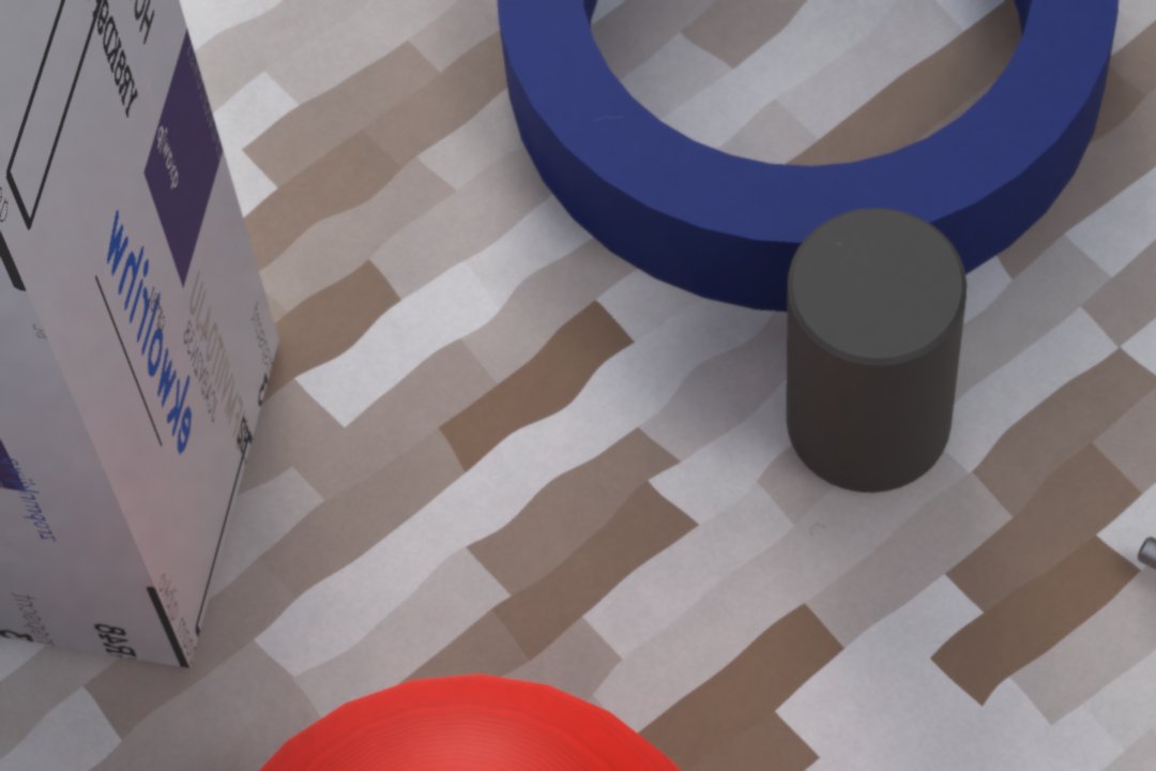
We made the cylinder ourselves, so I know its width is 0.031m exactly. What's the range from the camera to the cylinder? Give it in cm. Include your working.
True span ≈ 3.1 cm, as given
Edge pixels: (787, 347), (959, 352)
Span in pixels = sqrt((959 - 787)^2 + (352 - 347)^2) = 172 px
Focal length ≈ 3220 px
Distance = focal length * true span / span in pixels = 3220 * 3.1 / 172 = 58.0 cm
